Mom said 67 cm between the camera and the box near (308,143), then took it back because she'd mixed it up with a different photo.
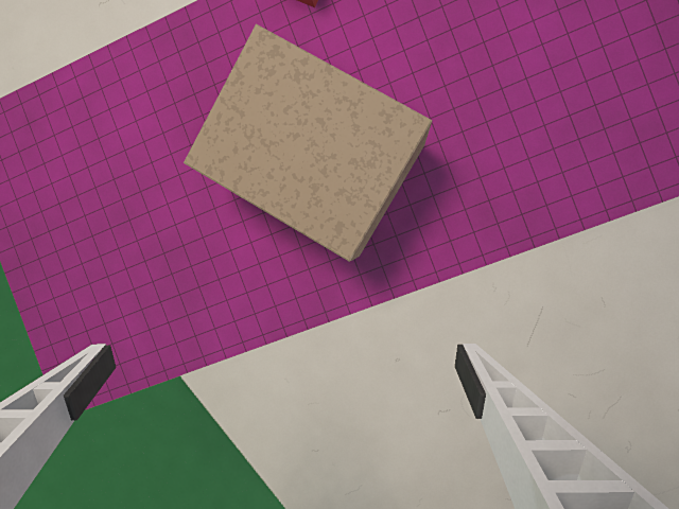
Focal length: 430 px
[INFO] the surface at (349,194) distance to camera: 23 cm
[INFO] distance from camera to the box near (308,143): 23 cm
